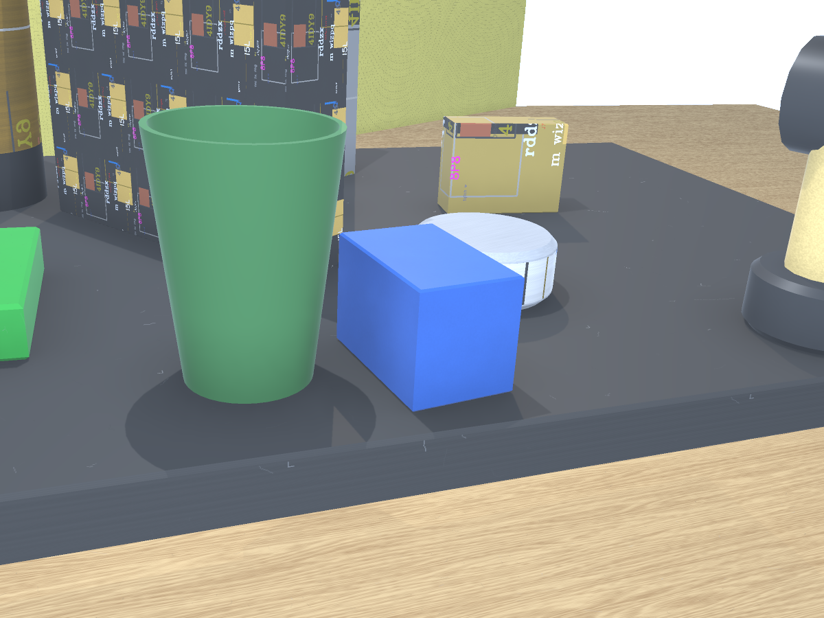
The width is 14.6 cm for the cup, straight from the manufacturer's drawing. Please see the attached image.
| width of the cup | 14.6 cm |
